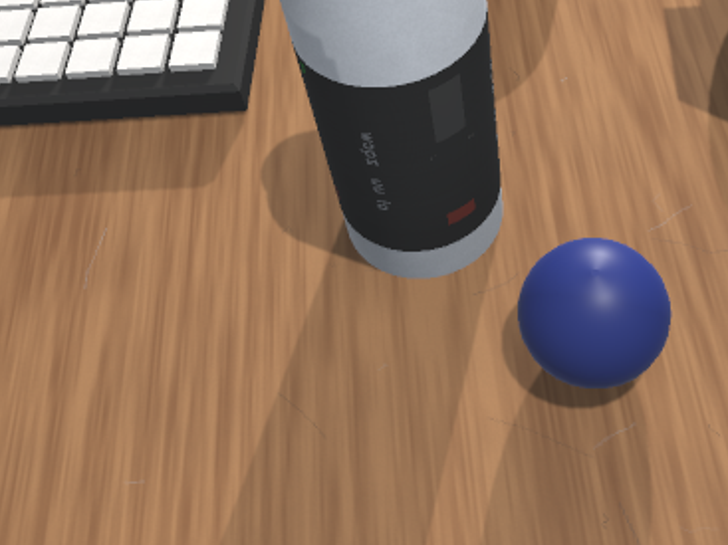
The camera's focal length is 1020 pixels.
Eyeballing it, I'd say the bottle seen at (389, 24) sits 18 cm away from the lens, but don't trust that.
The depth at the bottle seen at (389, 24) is 22.3 cm.
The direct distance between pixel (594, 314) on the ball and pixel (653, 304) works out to 1.6 cm.
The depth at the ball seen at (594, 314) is 25.1 cm.
